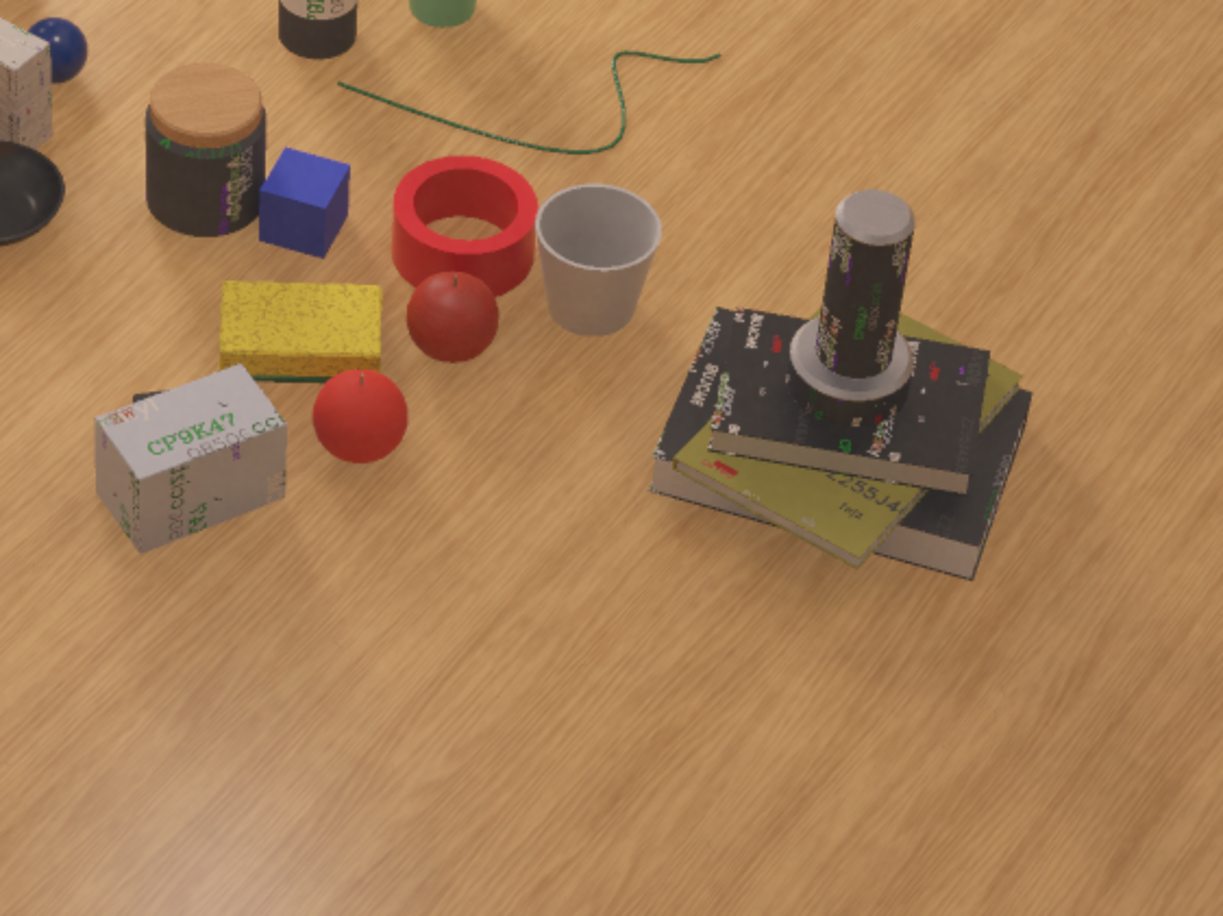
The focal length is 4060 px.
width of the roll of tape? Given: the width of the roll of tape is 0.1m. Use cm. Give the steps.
Physical size ≈ 10.0 cm (your figure)
So the width is 10.0 cm.
